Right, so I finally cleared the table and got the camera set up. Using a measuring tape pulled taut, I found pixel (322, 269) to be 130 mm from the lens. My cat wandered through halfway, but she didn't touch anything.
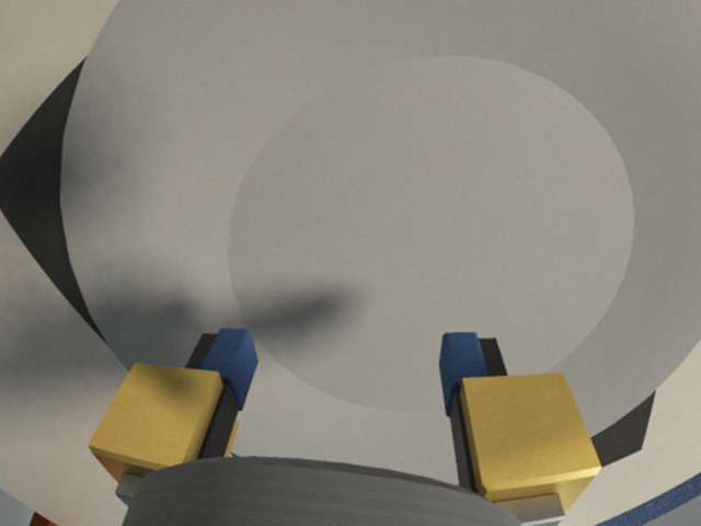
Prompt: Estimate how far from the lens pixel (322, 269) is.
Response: Pixel (322, 269) has a depth from the camera of 130 mm.

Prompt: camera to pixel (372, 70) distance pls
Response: In camera coordinates, pixel (372, 70) has a depth of 95 mm.

